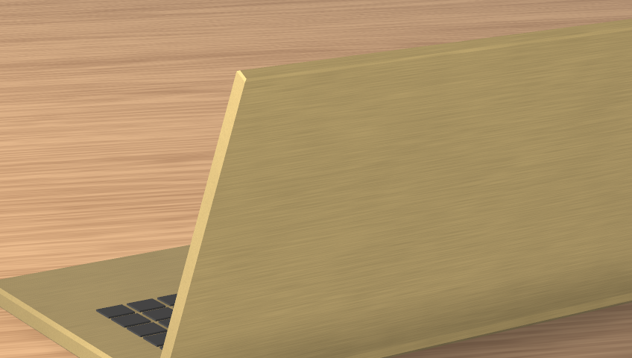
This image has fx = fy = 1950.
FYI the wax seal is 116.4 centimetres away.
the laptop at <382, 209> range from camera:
94.5 centimetres
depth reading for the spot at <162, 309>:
107.6 centimetres
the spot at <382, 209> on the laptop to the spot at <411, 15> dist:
116.7 centimetres
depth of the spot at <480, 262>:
101.5 centimetres
